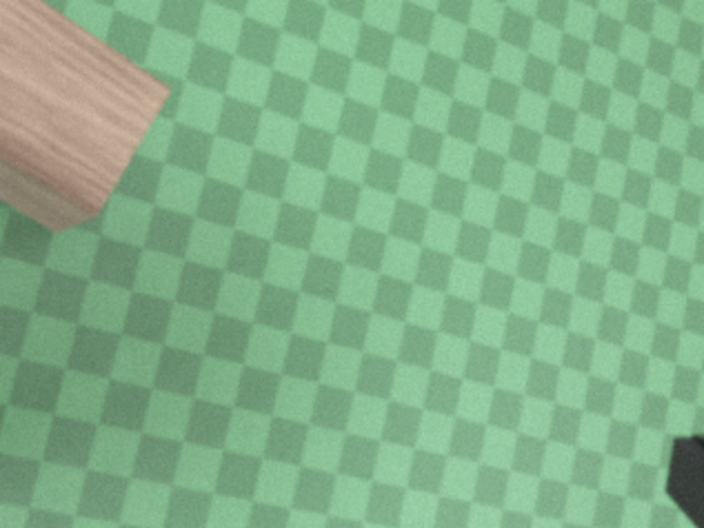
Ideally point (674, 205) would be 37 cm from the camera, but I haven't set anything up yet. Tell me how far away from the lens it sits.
~40 cm
